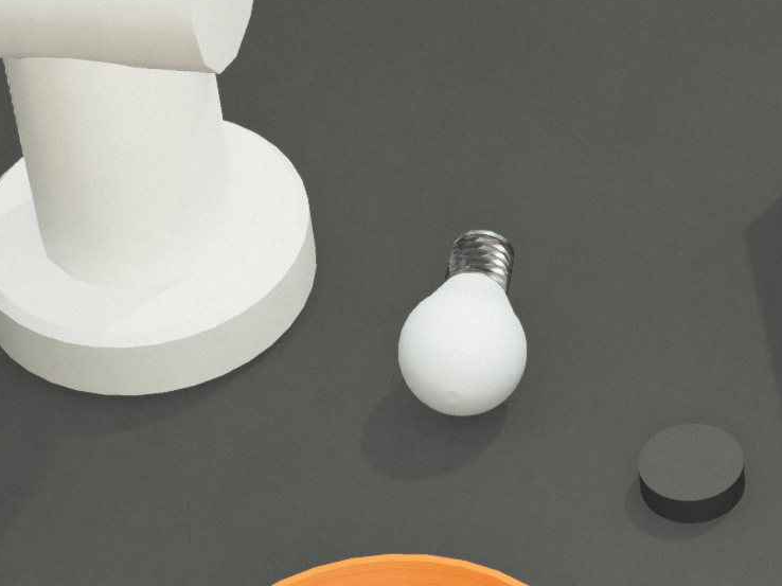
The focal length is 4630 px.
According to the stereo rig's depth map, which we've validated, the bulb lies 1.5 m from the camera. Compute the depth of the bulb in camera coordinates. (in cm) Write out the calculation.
Depth = 150.0 cm (your figure)
Answer: 150.0 cm
